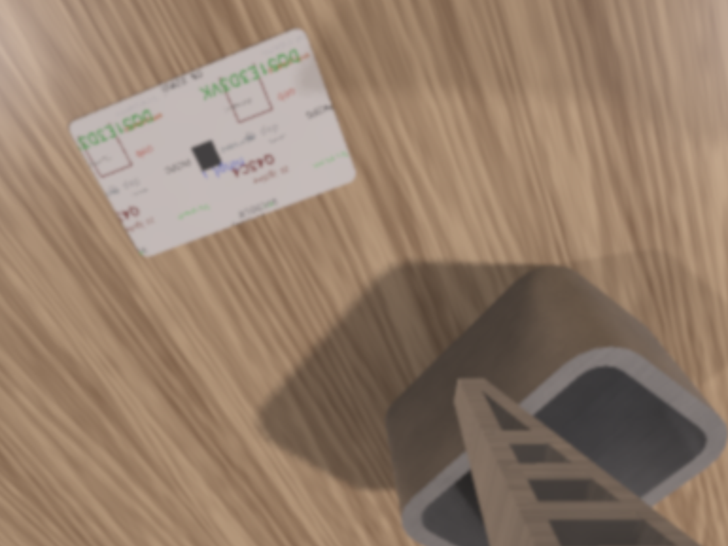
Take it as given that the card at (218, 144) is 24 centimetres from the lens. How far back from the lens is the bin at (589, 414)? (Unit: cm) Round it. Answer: approximately 30 centimetres
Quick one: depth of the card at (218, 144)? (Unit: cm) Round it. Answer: 24 centimetres
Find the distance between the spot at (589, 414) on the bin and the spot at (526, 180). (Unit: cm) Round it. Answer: approximately 11 centimetres
